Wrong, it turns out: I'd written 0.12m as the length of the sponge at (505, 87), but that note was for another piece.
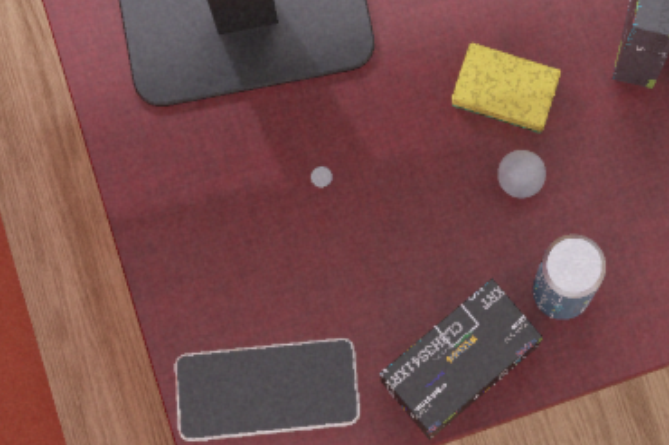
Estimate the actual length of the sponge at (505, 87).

0.09m

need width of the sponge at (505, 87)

0.06m

